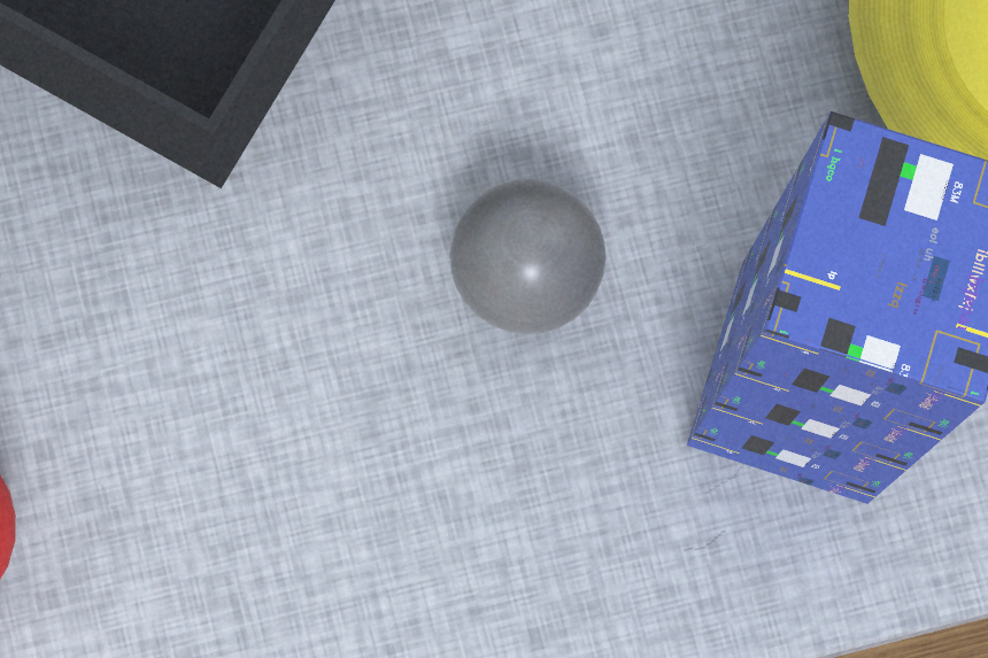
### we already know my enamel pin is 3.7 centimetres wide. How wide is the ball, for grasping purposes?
It's about 5.6 centimetres across.

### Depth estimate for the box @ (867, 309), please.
89.6 centimetres.

